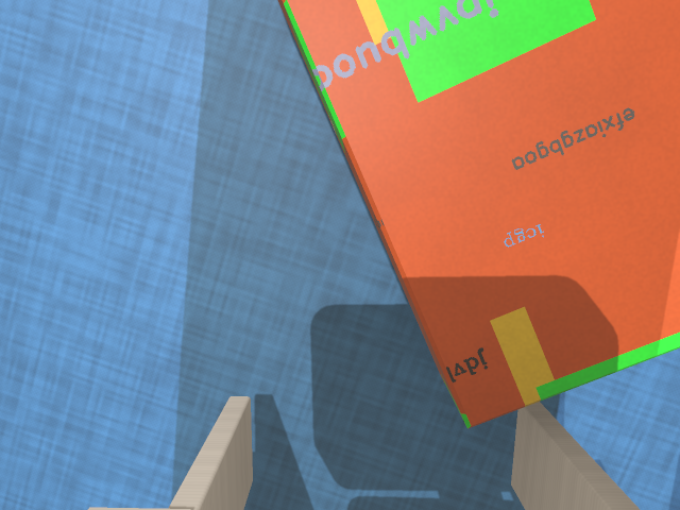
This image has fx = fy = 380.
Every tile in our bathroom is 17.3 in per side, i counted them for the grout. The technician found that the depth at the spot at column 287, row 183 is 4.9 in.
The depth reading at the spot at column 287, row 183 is 4.9 in.
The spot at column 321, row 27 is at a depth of 3.4 in.
